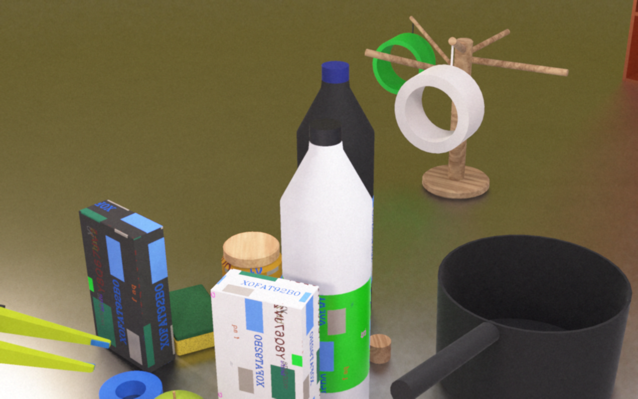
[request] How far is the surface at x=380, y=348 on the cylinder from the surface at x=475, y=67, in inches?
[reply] 43.5 inches
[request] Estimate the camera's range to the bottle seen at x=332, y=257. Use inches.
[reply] 33.3 inches
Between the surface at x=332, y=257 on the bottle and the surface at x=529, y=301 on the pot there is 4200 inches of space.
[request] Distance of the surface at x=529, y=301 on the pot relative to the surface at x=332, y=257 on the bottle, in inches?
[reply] I think there's been a mix-up: it looks like 13.5 inches, not 4200 inches.
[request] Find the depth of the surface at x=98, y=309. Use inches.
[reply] 40.9 inches
